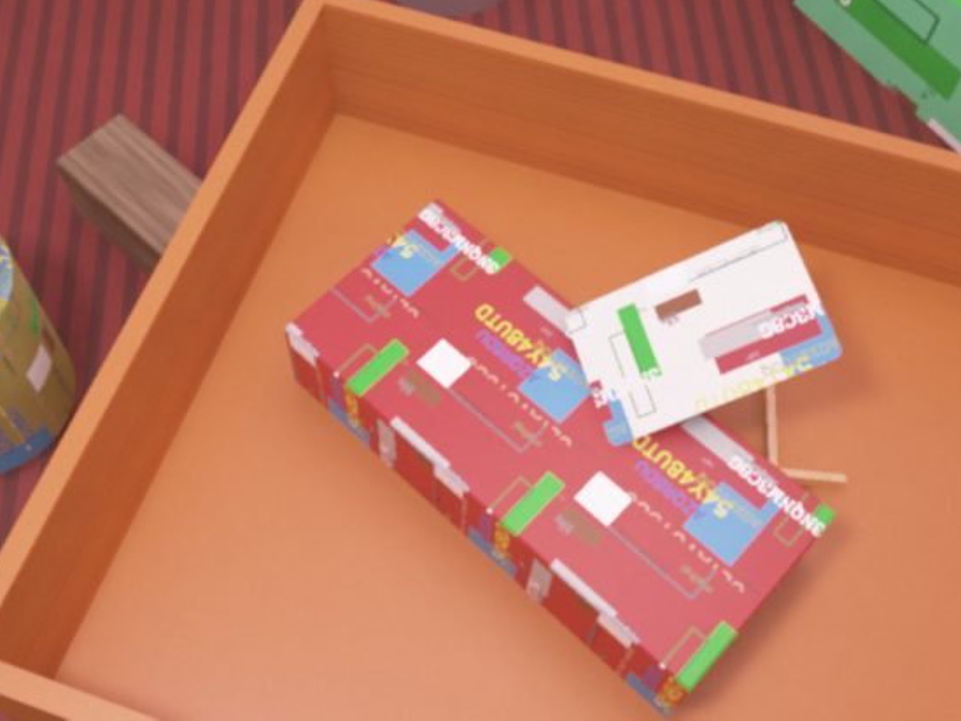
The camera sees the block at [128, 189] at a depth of 496 mm.
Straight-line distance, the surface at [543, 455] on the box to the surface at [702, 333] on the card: 71 mm.
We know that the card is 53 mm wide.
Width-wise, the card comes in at 53 mm.
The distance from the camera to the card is 426 mm.
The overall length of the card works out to 85 mm.
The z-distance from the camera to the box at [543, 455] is 427 mm.
